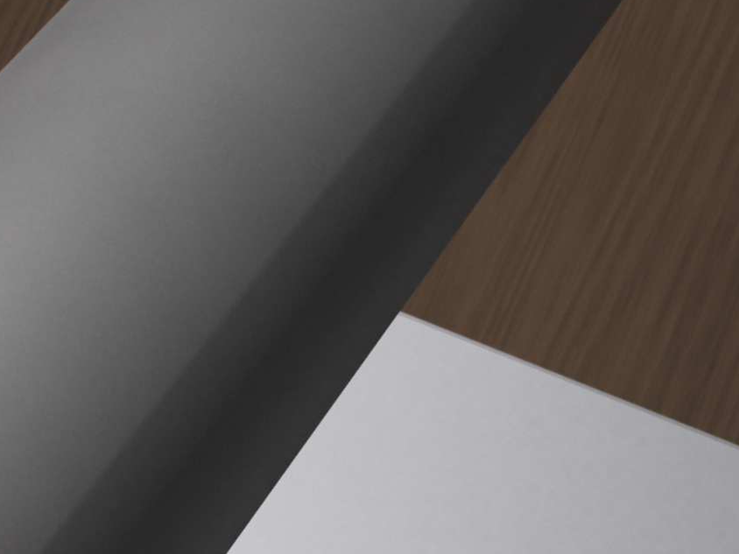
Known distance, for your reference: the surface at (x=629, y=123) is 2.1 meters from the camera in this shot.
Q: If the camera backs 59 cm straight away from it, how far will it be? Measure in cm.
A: 269 cm.
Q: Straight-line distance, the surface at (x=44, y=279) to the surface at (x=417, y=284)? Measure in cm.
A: 8.7 cm.
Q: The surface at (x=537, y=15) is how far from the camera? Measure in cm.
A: 46.7 cm.
